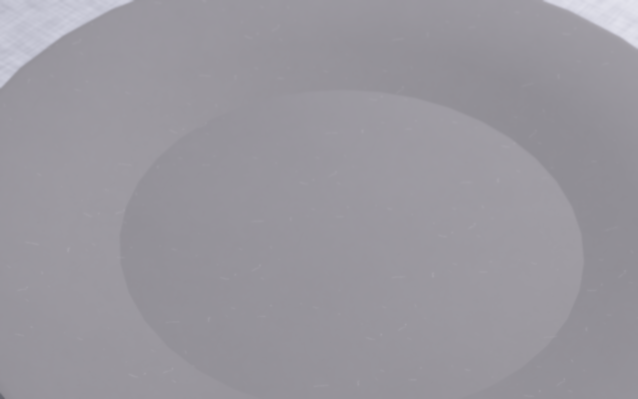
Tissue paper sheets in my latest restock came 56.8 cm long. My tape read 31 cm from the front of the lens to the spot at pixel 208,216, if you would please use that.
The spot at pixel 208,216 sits 31 cm from the camera.
